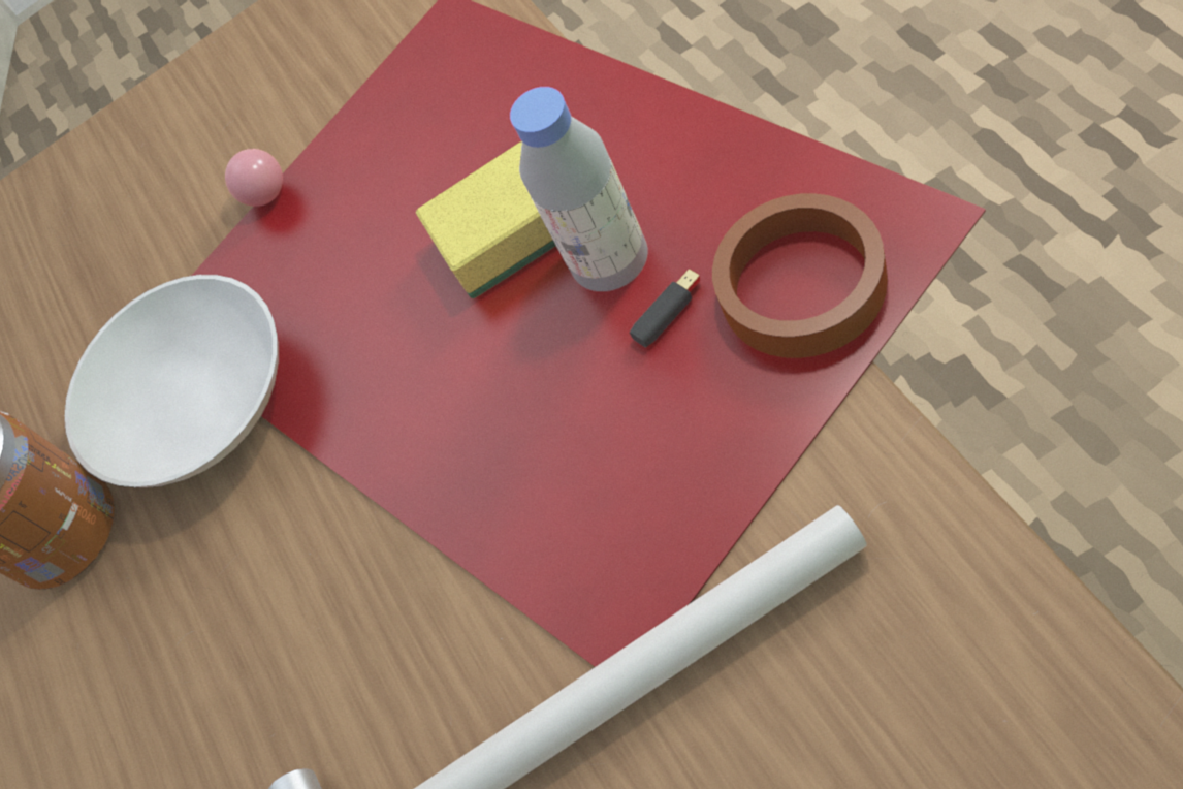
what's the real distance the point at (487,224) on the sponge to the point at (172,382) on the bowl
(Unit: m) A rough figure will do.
0.24 meters
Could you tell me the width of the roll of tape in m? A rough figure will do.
0.09 meters
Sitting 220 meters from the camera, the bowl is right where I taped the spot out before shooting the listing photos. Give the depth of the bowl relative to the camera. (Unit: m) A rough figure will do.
That 220 meters doesn't fit this picture. I'd estimate 0.86 meters.
